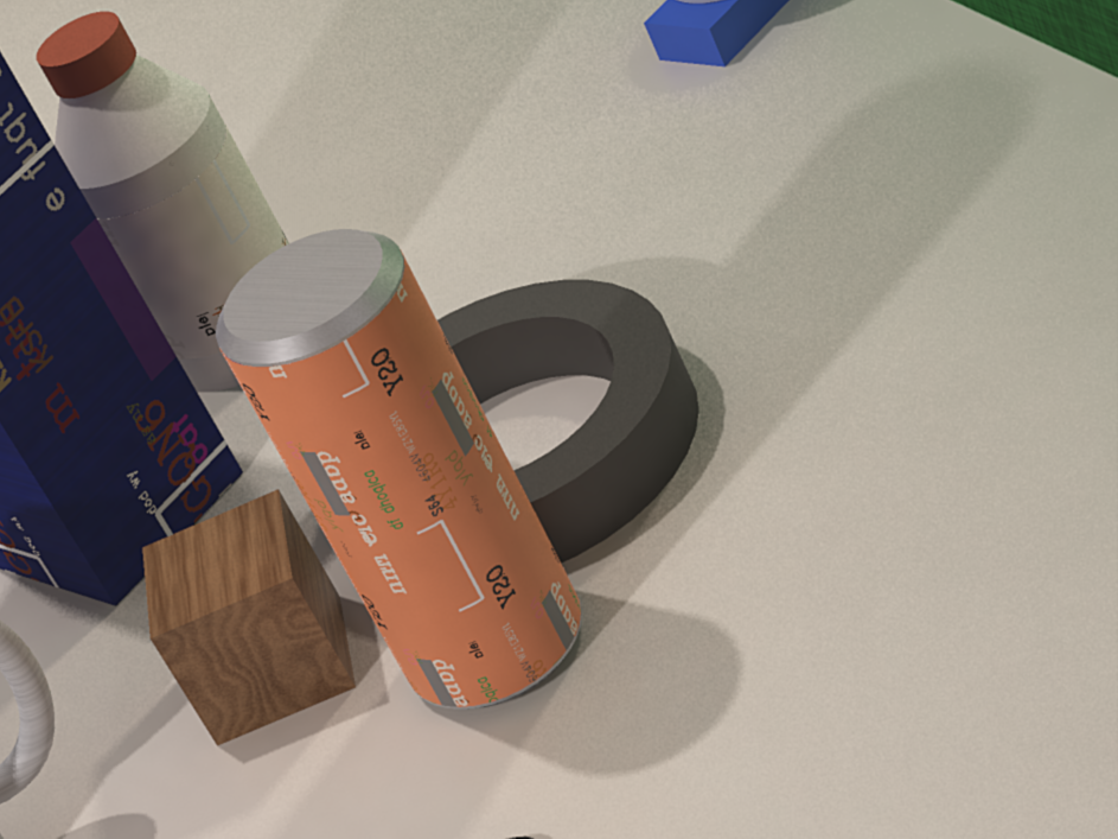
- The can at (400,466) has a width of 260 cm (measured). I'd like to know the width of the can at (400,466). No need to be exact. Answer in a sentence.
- I think there's been a mix-up: it looks like 5 cm, not 260 cm.
